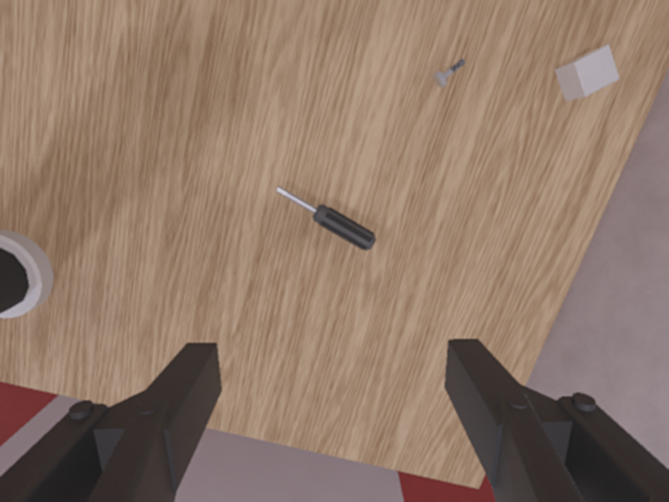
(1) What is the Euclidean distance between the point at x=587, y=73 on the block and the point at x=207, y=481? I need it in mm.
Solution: around 758 millimetres
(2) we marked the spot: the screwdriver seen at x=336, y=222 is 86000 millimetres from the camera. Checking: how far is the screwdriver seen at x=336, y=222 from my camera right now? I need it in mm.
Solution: 86000 millimetres can't be right. It looks like about 370 millimetres.
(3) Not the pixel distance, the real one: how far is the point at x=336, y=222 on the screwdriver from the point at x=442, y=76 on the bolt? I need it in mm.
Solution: around 163 millimetres
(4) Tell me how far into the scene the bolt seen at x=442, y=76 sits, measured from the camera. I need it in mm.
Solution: around 343 millimetres
